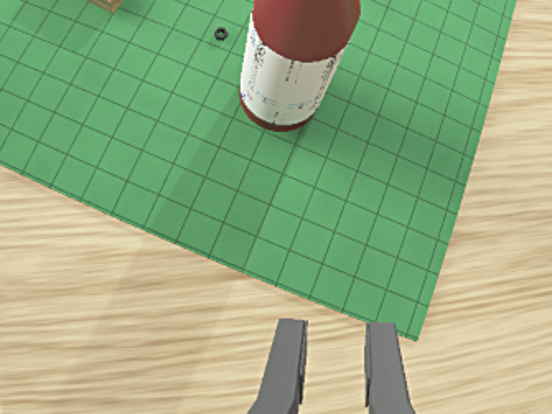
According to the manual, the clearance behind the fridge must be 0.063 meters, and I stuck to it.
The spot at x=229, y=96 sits 0.456 meters from the camera.
